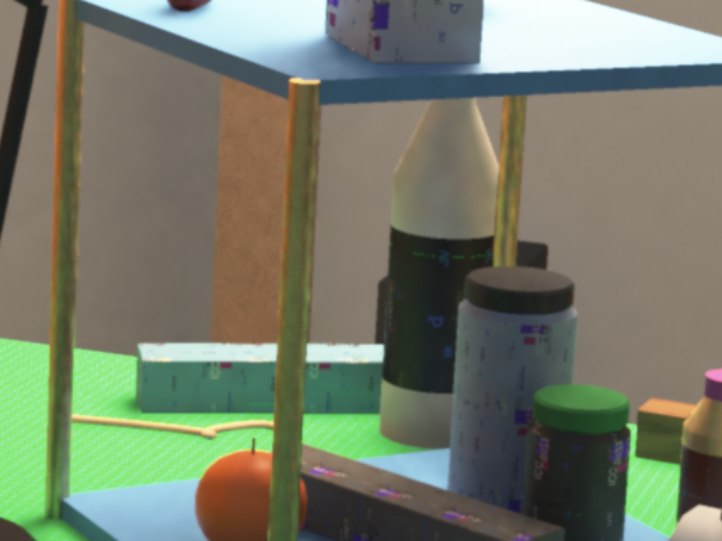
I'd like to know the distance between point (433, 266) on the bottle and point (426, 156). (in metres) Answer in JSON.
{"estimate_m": 0.08}

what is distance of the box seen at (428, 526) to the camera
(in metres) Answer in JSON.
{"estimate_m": 1.66}

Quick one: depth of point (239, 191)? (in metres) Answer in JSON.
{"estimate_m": 3.82}

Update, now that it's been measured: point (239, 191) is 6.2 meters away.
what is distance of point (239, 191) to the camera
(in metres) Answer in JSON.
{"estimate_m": 6.2}

